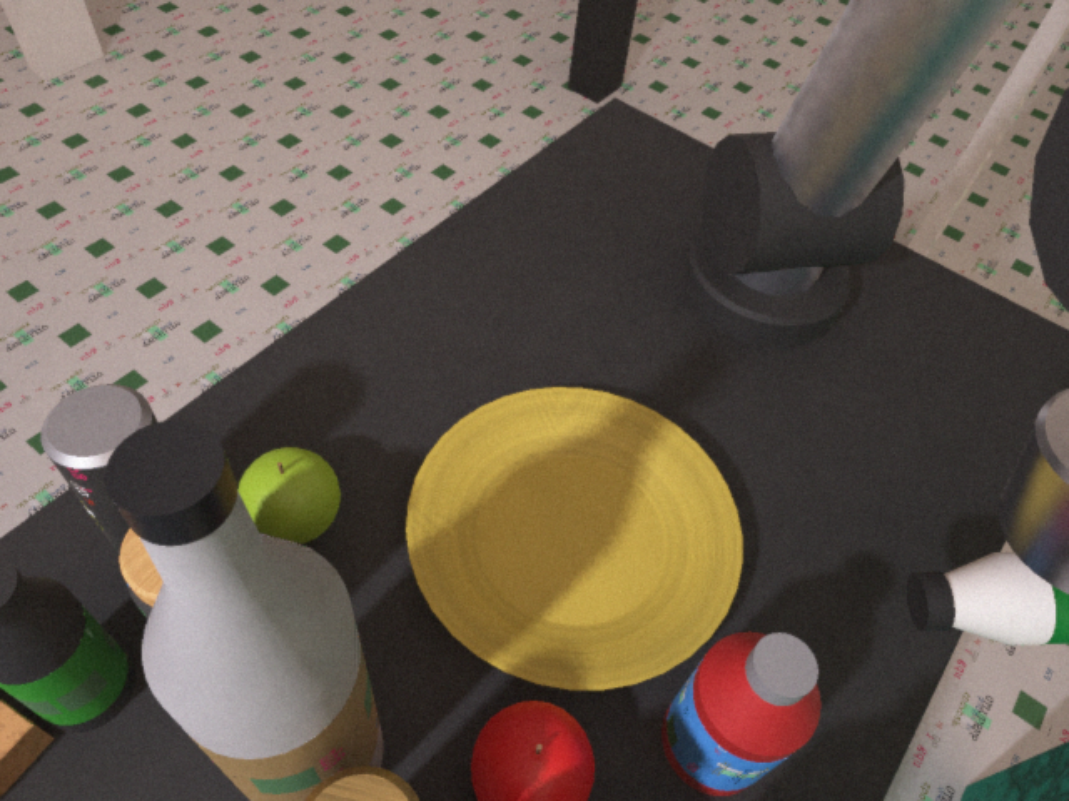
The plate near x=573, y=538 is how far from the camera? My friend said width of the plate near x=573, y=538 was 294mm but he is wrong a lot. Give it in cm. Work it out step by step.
True size: about 21.5 cm
Opposite edges: (408, 538), (740, 538)
Size in pixels = 740 - 408 = 332 px
Focal length: about 820 px
Distance = focal length * true size / size in pixels = 820 * 21.5 / 332 = 53.1 cm
